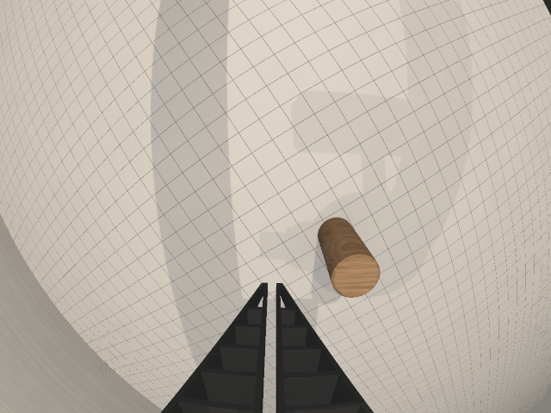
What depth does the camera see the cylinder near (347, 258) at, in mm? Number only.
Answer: 120
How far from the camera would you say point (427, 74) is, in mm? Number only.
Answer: 147
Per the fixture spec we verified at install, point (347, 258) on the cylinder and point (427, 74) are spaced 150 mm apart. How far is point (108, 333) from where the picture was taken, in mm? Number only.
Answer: 230
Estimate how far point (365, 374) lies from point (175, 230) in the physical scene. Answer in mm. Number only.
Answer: 248
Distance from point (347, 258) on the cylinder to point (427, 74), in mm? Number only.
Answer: 150
